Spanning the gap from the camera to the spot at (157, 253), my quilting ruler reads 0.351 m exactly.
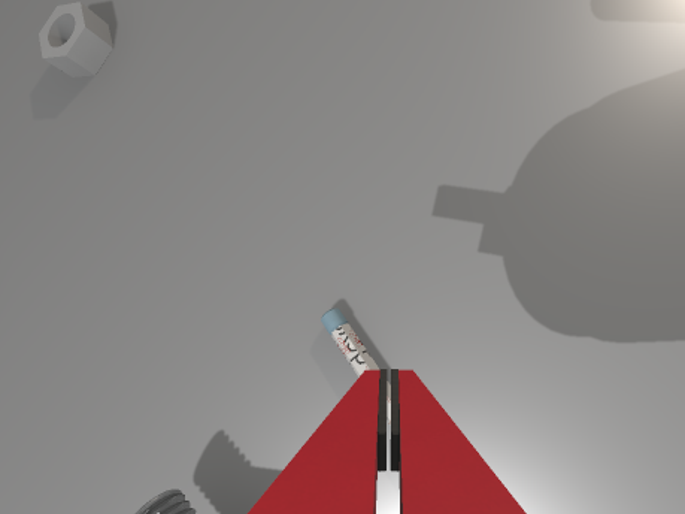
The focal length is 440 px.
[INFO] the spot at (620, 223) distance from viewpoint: 0.223 m
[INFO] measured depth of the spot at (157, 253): 0.351 m
